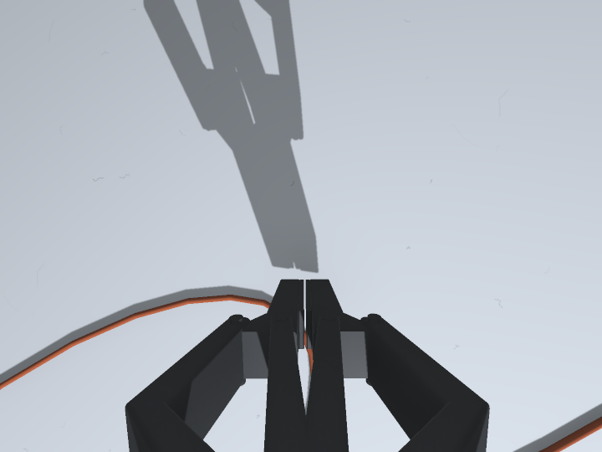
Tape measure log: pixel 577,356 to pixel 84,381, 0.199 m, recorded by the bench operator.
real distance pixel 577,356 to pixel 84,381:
0.199 m
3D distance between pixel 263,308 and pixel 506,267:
0.096 m
